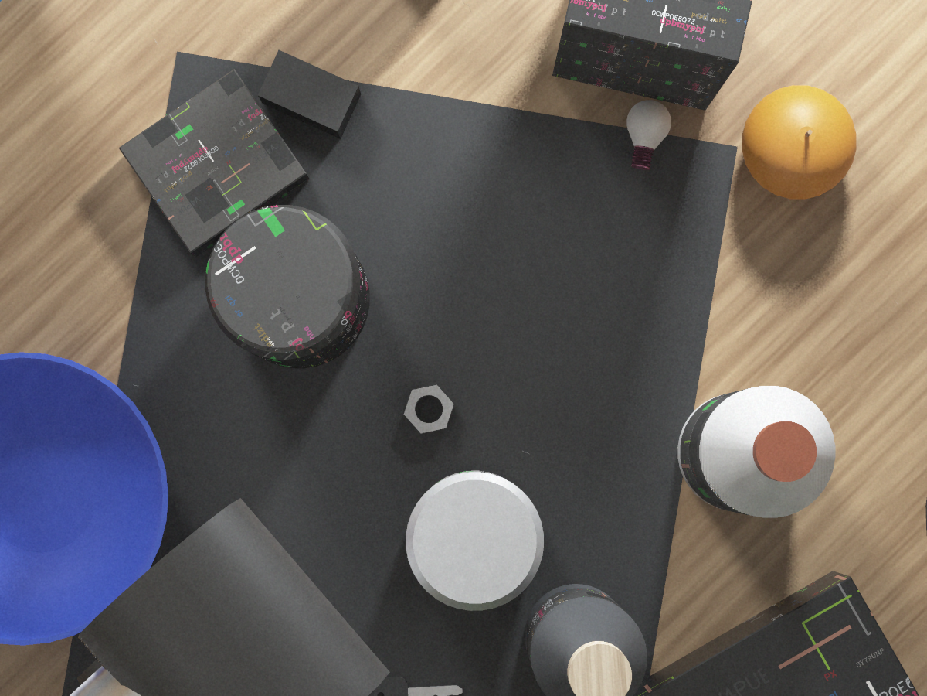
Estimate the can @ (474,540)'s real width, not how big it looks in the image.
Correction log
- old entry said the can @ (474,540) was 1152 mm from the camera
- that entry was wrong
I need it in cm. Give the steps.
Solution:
Distance from the camera ≈ 116.0 cm
Edge pixels: (421, 498), (528, 584)
Size in pixels = √((528 - 421)² + (584 - 498)²) = 137 px
Focal length ≈ 2170 px
Real size = distance from the camera · size in pixels / focal length = 116.0 · 137 / 2170 = 7.3 cm
